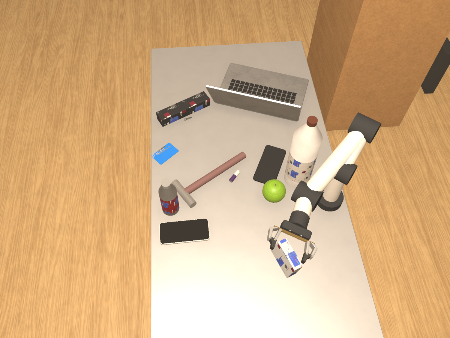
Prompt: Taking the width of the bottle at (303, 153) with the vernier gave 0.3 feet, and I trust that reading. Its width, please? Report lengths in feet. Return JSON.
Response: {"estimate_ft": 0.3}

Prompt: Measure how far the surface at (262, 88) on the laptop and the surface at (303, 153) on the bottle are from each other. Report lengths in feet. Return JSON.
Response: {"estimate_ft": 1.8}

